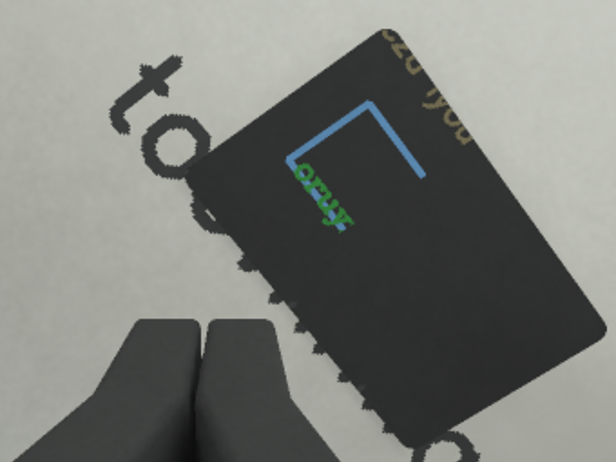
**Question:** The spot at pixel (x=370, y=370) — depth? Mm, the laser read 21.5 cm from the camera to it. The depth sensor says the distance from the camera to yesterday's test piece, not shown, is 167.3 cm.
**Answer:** 21.5 cm

